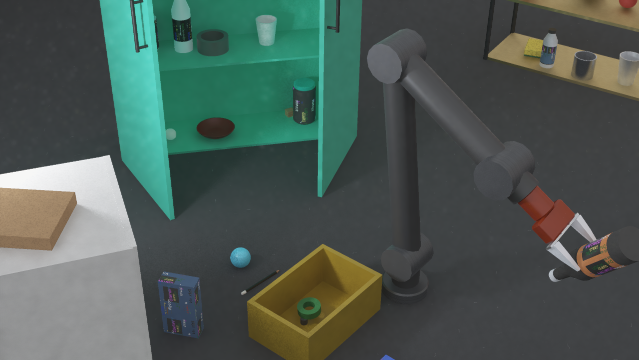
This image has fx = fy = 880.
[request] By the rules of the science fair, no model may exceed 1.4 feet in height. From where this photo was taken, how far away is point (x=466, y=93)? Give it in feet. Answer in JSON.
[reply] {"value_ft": 11}
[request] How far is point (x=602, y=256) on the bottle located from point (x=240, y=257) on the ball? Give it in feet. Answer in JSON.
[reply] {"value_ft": 3.3}
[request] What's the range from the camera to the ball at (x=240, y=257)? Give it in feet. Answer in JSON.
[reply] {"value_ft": 8.1}
